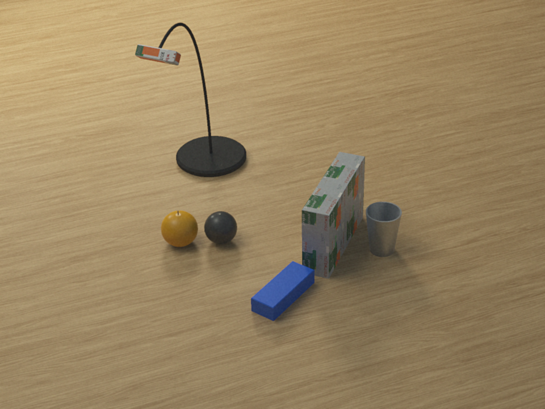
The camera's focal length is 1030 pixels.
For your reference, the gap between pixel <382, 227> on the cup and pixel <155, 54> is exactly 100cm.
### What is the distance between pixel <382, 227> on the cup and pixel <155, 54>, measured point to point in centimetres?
The 3D distance between pixel <382, 227> on the cup and pixel <155, 54> comes to 100 cm.

